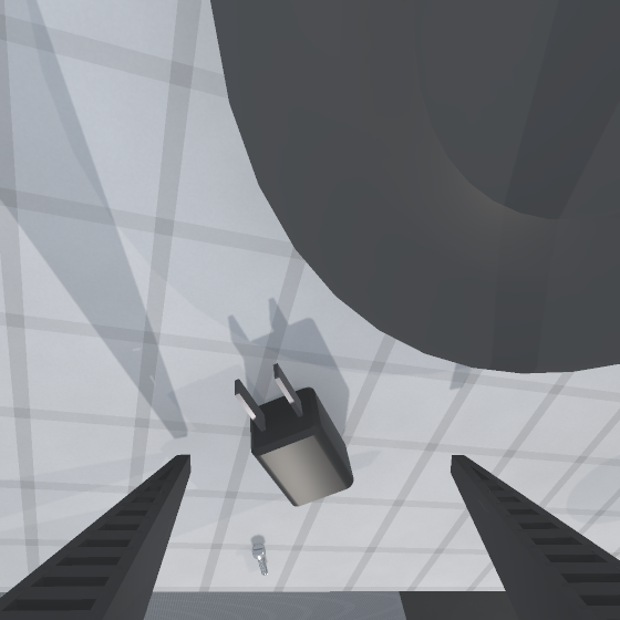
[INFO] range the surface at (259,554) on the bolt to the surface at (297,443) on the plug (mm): 89
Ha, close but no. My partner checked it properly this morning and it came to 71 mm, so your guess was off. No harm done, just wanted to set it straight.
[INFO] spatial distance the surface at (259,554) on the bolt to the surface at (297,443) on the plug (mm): 71
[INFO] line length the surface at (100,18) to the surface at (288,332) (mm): 71
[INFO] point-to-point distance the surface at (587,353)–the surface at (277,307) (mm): 72
